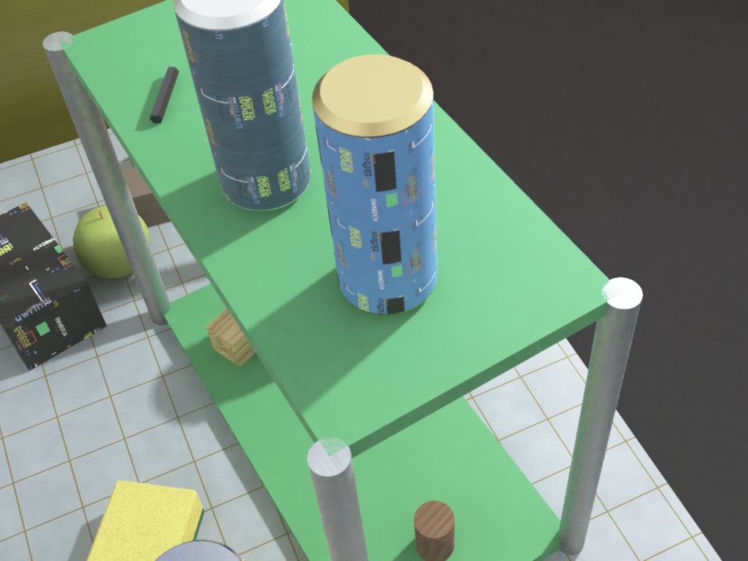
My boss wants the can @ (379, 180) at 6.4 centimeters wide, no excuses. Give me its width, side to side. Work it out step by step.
Depth: about 46.6 cm
Edge pixels: (324, 192), (434, 177)
Size in pixels = sqrt((434 - 324)^2 + (192 - 177)^2) = 111 px
Focal length: about 1010 px
Real size = depth * size in pixels / focal length = 46.6 * 111 / 1010 = 5.1 cm
